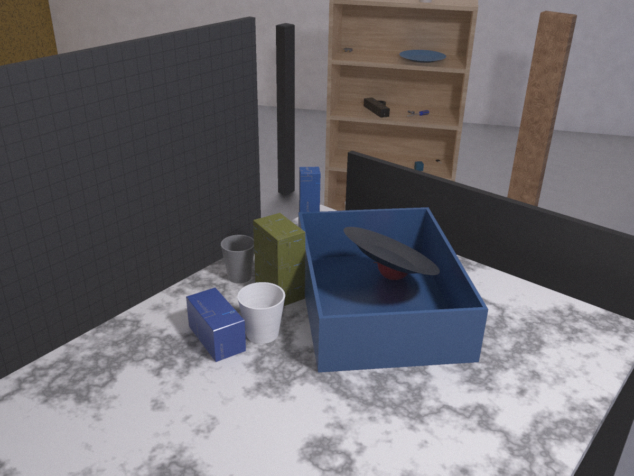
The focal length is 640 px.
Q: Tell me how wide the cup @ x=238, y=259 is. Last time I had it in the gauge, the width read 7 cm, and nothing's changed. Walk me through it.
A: Physical size = 7.0 cm (your figure)
So the width is 7.0 cm.
